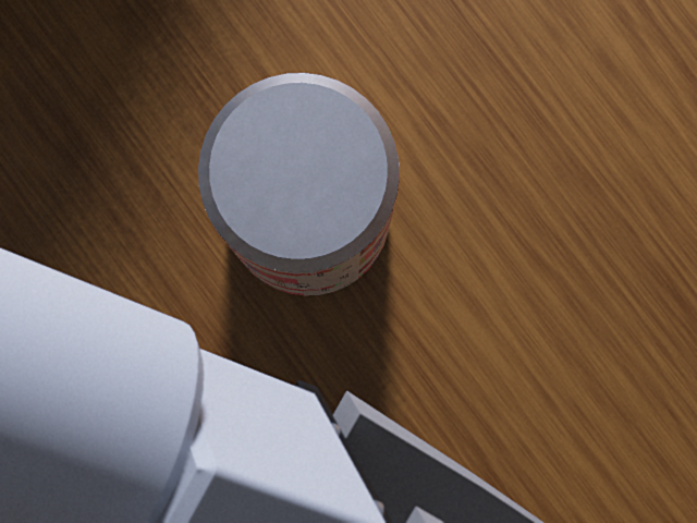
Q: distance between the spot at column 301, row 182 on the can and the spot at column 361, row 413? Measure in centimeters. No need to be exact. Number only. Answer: 16
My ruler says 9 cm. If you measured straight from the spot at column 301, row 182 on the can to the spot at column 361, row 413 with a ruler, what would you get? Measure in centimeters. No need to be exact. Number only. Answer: 9
